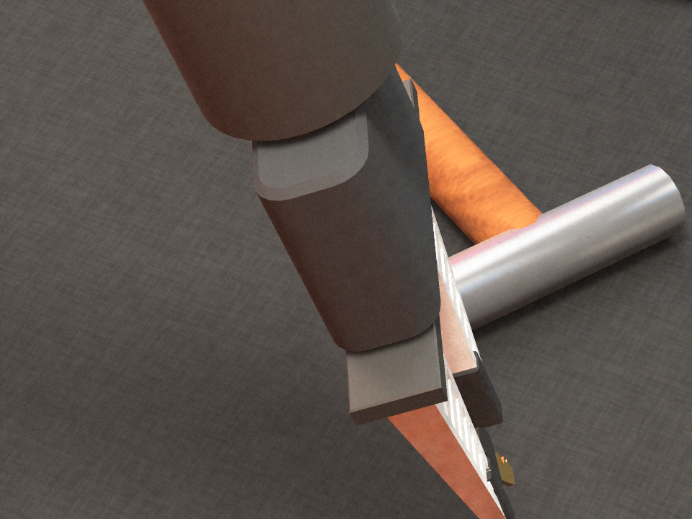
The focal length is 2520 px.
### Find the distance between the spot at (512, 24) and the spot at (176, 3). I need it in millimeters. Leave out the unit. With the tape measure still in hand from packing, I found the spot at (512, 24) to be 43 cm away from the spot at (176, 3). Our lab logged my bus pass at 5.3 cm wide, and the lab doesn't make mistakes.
430

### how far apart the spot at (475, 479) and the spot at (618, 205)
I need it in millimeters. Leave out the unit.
232

